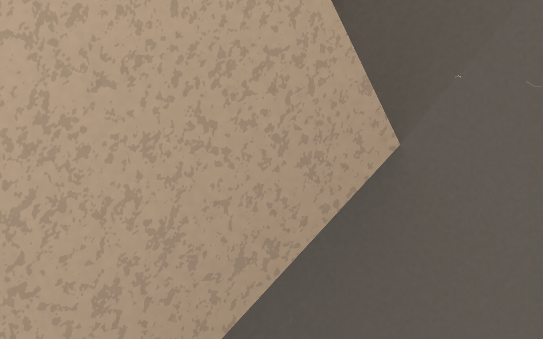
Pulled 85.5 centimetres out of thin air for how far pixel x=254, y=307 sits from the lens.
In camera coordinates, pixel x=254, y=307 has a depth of 50.5 centimetres.
